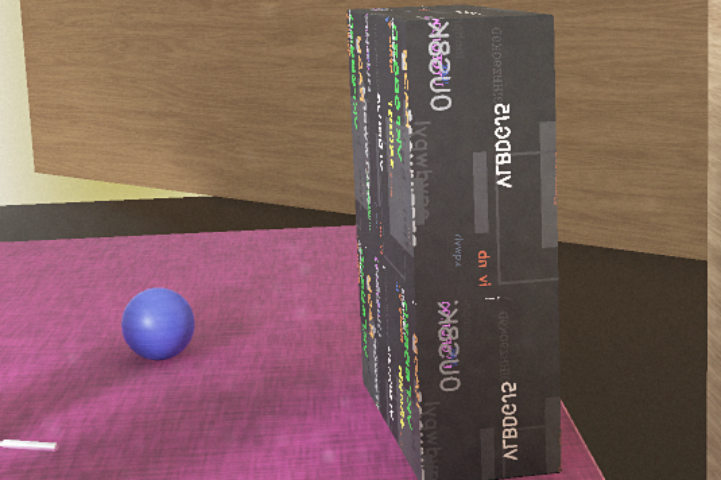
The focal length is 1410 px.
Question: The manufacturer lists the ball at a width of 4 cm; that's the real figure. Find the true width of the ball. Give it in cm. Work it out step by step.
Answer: Physical size: about 4.0 cm (your figure)
No estimate is needed, so the answer is 4.0 cm.
